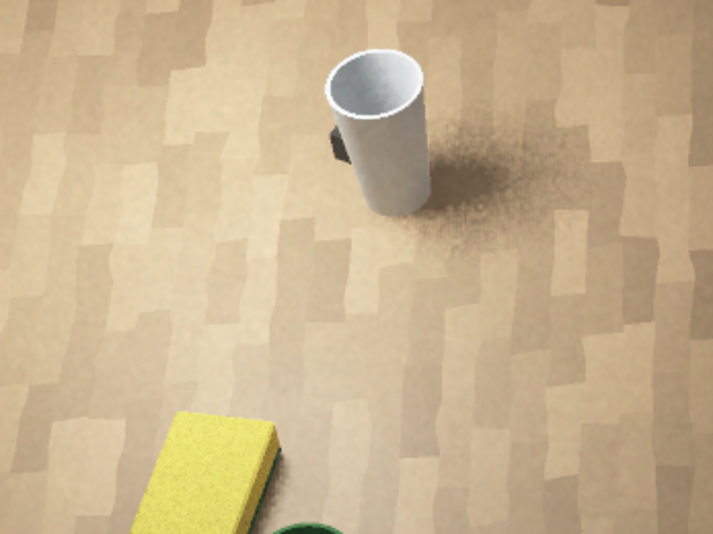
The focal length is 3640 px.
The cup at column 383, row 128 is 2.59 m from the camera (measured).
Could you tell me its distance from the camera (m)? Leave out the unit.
2.59
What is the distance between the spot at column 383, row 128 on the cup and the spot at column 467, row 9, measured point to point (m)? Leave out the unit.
0.25
